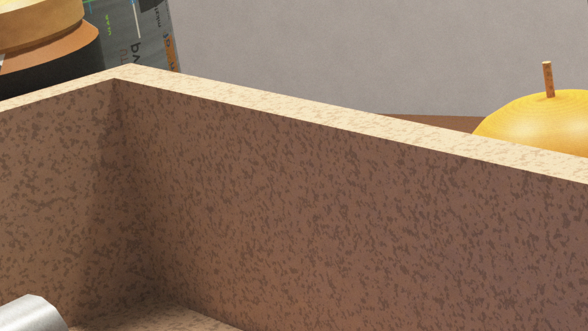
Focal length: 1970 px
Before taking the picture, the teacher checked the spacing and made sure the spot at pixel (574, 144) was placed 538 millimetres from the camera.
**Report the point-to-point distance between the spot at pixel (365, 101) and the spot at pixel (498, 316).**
3722 millimetres.

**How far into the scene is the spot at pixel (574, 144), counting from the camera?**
538 millimetres.

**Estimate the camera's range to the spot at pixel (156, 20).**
717 millimetres.

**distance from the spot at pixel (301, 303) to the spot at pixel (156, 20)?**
199 millimetres.

